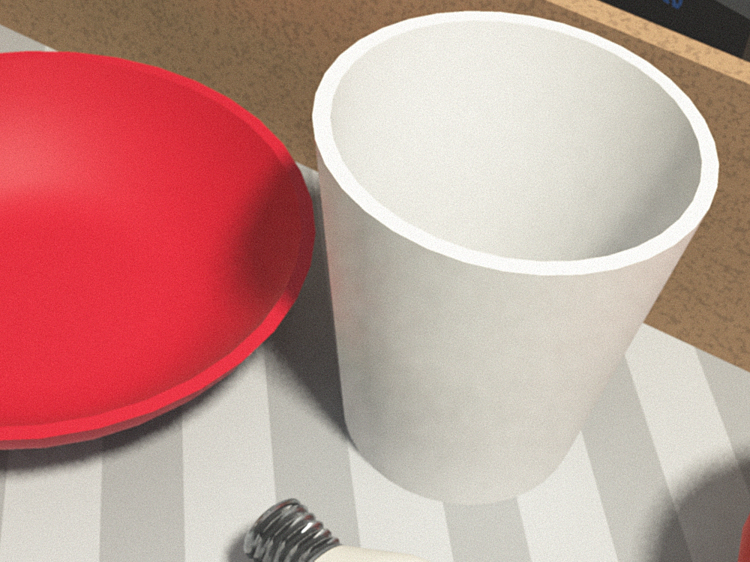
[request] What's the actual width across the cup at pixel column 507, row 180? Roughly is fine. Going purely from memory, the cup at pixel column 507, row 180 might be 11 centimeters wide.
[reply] 7 centimeters or so.
